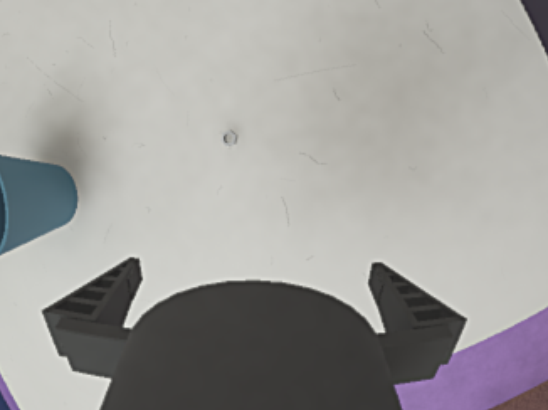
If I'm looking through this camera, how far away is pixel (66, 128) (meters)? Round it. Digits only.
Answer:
0.27
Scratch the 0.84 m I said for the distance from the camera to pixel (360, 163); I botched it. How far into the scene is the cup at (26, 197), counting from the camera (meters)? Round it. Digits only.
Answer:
0.21
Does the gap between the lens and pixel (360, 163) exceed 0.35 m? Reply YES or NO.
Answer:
NO
